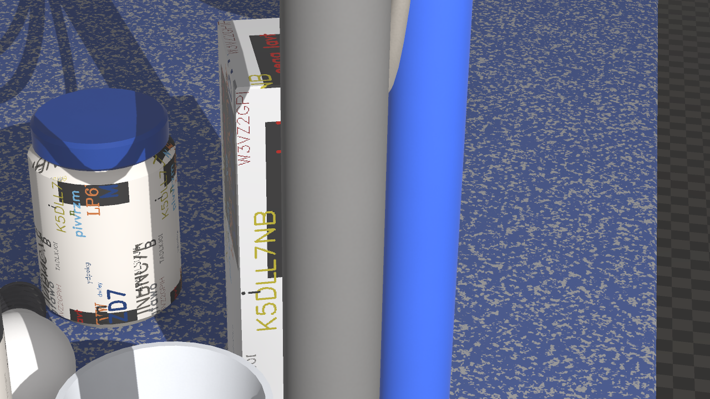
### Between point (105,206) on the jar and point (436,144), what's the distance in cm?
Just about 25.3 cm.

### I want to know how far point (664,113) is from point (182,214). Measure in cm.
My estimate is 196.1 cm.

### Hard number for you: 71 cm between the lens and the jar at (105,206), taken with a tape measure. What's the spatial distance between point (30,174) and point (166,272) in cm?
It comes to 8.6 cm.

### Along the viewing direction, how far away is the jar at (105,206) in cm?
The depth is 71 cm.

